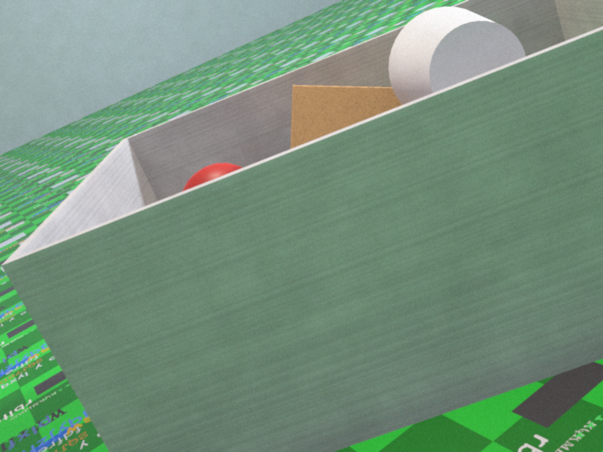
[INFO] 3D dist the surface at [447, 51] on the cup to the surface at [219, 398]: 22.6 cm
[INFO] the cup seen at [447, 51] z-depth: 39 cm
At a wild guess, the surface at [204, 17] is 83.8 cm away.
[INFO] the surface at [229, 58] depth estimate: 333.7 cm
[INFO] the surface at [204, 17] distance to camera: 372.3 cm
